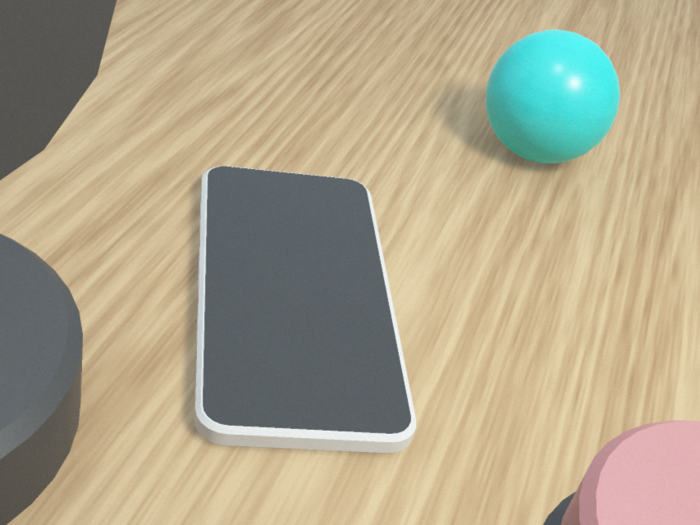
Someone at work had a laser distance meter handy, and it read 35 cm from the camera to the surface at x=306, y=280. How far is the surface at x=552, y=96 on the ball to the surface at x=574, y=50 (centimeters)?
2.3 cm.

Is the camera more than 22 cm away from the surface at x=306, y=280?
Yes.

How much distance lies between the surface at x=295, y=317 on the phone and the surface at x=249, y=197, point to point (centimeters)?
6.9 cm.

